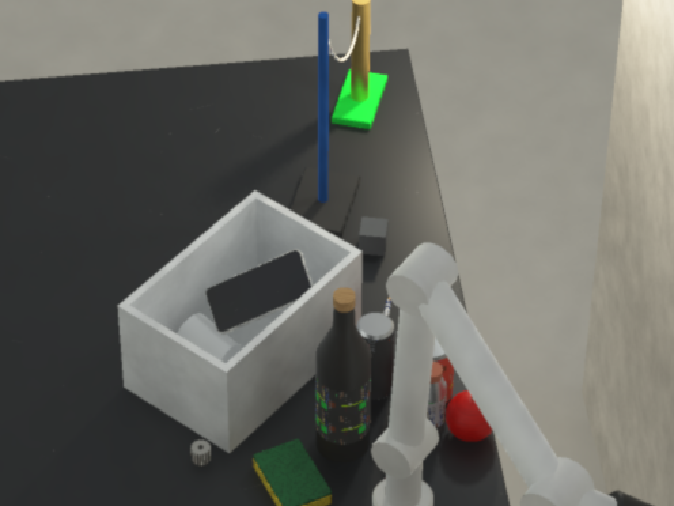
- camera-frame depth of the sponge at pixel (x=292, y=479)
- 3.71 m
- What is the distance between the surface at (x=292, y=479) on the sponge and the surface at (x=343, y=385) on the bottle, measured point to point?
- 0.16 m
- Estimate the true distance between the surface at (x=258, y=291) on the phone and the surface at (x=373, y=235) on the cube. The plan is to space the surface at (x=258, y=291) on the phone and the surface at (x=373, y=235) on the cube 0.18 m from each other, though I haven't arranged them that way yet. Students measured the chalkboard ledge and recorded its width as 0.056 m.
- 0.27 m
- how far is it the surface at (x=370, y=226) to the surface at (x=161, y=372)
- 0.45 m
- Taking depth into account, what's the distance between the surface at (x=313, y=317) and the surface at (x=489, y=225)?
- 1.65 m
